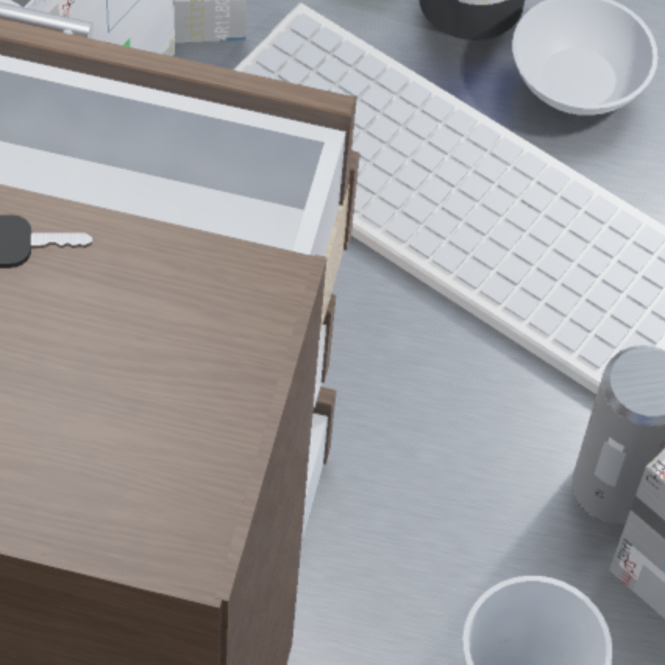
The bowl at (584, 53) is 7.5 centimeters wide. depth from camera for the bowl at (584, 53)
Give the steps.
Actual span = 7.5 cm (your figure)
Opposite edges: (536, 5), (630, 99)
Span in the image = sqrt((630 - 536)^2 + (99 - 5)^2) = 133 px
Focal length: about 2260 px
Distance from the camera = focal length * actual span / span in the image = 2260 * 7.5 / 133 = 127.4 cm
